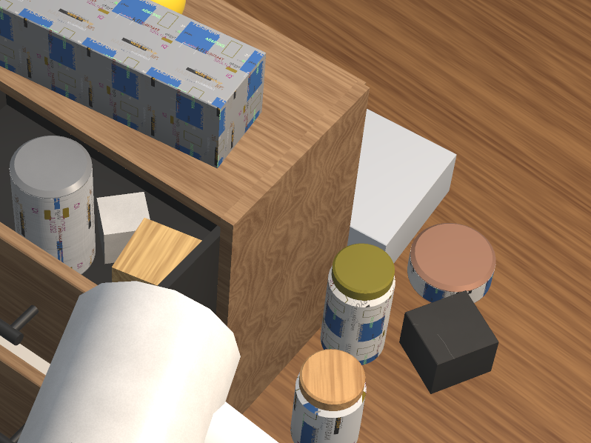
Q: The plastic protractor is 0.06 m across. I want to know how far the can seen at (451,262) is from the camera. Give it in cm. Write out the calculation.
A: True size ≈ 8.5 cm
Edge pixels: (408, 262), (495, 262)
Size in the image = 495 - 408 = 87 px
Focal length ≈ 1770 px
Depth = focal length × true size / size in the image = 1770 × 8.5 / 87 = 172.9 cm
